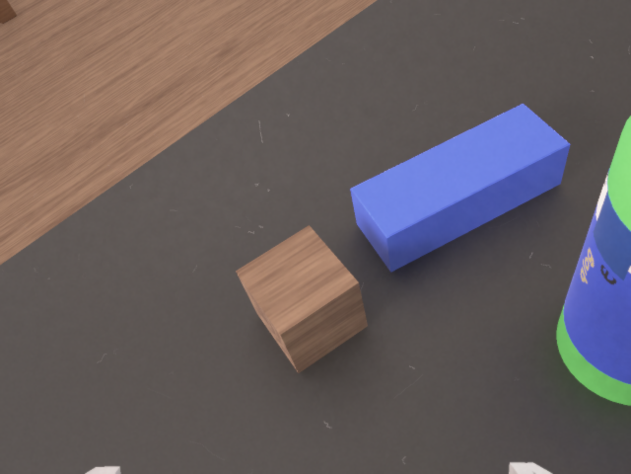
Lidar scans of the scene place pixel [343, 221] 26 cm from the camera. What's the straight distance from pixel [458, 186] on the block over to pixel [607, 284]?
8 cm
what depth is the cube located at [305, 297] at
20 cm
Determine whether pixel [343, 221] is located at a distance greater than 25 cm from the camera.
Yes
